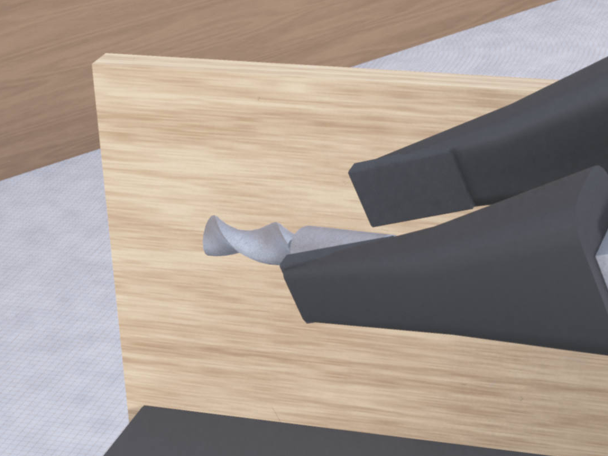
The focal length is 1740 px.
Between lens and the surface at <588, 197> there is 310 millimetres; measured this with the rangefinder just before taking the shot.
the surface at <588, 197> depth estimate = 310 millimetres
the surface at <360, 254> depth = 343 millimetres
